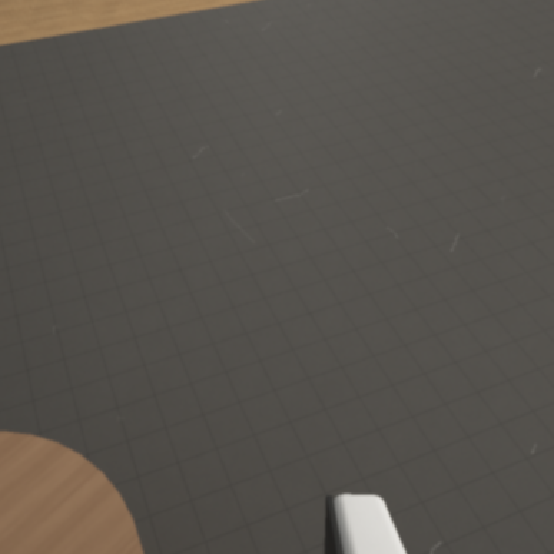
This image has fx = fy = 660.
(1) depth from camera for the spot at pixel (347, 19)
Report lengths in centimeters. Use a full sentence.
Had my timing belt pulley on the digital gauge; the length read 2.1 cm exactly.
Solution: The range from the camera to the spot at pixel (347, 19) is 31.4 cm.
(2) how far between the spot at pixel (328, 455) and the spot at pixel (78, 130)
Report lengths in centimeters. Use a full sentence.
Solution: Measured point to point, the spot at pixel (328, 455) and the spot at pixel (78, 130) are 15.6 cm apart.
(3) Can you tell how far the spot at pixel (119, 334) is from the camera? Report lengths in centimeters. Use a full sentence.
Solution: The camera sees the spot at pixel (119, 334) at a depth of 18.4 cm.
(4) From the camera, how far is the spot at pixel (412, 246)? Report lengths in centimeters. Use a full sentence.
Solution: The distance between the lens and the spot at pixel (412, 246) is 21.3 cm.
